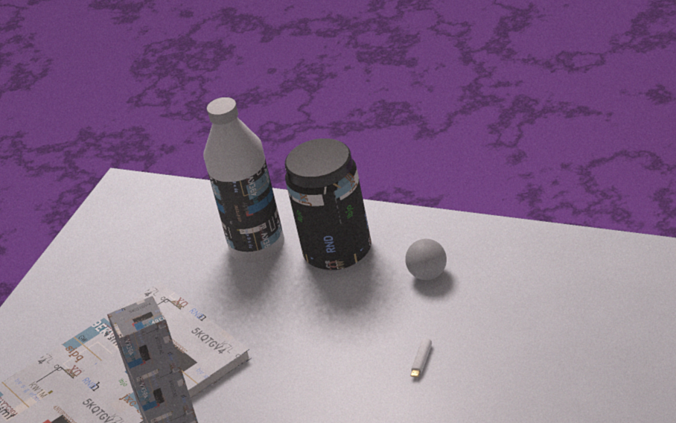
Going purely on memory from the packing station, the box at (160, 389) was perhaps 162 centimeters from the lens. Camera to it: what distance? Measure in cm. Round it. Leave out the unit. 146
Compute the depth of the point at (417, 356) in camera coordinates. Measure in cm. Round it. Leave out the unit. 160
